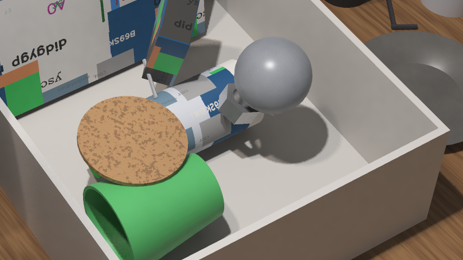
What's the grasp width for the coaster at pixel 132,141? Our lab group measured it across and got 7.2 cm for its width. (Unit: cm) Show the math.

Actual span = 7.2 cm (from the question)
So the width is 7.2 cm.
